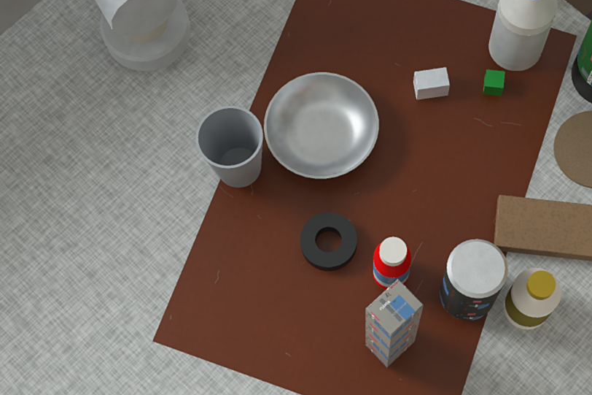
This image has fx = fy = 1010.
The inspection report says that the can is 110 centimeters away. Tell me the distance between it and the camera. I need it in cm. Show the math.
Distance ≈ 110.0 cm (your figure)
There's nothing to calculate: the depth is 110.0 cm.
